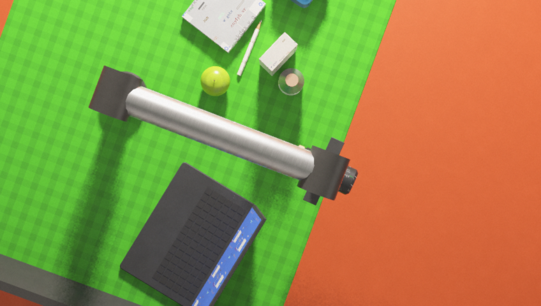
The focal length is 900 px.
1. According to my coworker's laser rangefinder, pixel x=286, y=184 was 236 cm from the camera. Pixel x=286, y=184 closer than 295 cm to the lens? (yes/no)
Yes
